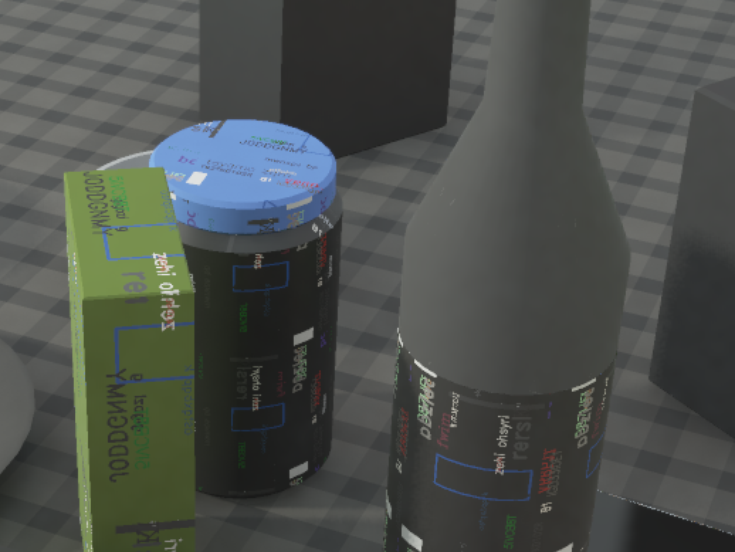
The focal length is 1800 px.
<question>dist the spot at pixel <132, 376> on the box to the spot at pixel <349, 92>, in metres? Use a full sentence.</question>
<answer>In the real scene, the spot at pixel <132, 376> on the box and the spot at pixel <349, 92> are separated by 0.45 m, point to point.</answer>
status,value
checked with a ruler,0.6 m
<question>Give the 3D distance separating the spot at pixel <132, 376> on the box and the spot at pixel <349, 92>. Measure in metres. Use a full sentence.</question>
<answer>The Euclidean distance from the spot at pixel <132, 376> on the box to the spot at pixel <349, 92> measures 0.6 m.</answer>
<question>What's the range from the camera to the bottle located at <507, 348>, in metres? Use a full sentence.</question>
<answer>The bottle located at <507, 348> has a depth from the camera of 0.79 m.</answer>
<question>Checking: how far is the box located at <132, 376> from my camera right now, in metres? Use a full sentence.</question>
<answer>The distance between the lens and the box located at <132, 376> is 0.83 m.</answer>
